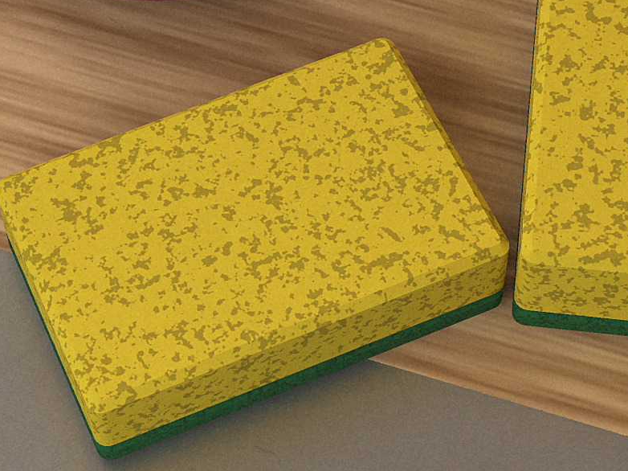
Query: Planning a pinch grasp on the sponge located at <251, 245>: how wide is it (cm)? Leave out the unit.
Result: 6.6
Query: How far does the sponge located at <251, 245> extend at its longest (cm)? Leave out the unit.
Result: 9.7
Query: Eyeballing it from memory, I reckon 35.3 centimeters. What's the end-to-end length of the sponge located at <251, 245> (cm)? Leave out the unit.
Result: 9.7
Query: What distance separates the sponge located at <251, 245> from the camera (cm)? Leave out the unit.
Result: 44.1
